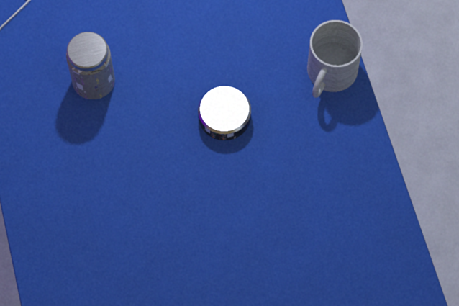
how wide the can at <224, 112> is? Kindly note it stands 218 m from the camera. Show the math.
218 m can't be right, so I'll go by the picture.
Distance ≈ 218.0 cm
Endpoints: (198, 112), (250, 112)
Size in pixels = 250 - 198 = 52 px
Focal length ≈ 1370 px
Real size = distance · size in pixels / focal length = 218.0 · 52 / 1370 = 8.3 cm
